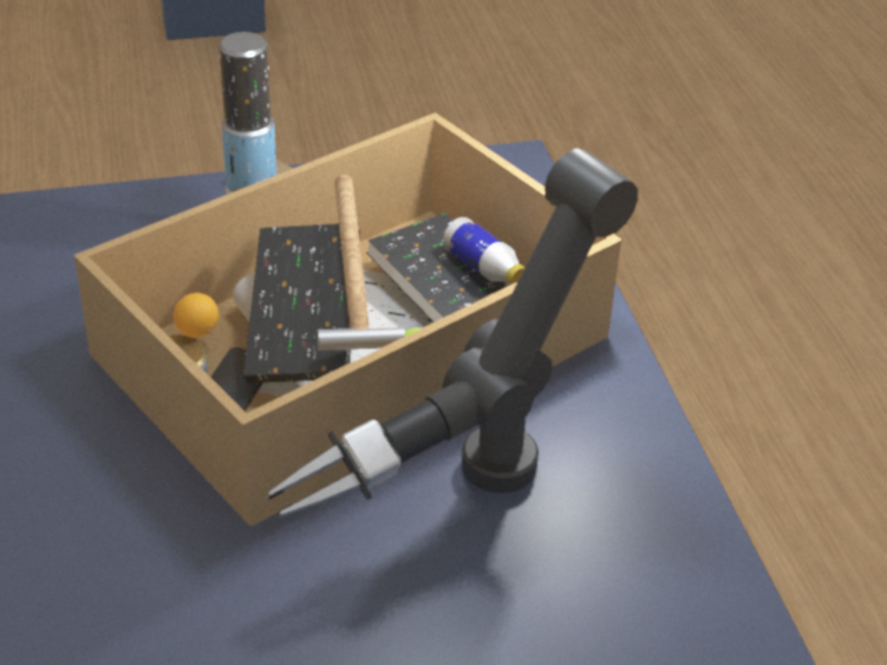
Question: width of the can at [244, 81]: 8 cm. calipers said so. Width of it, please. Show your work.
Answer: True size = 8.0 cm, as given
Answer: 8.0 cm
